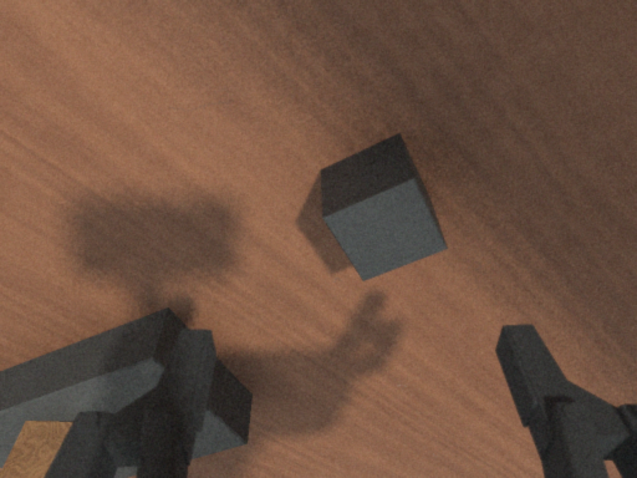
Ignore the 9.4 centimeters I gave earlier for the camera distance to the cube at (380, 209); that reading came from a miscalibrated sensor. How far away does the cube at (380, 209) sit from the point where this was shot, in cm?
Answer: 16.1 centimeters
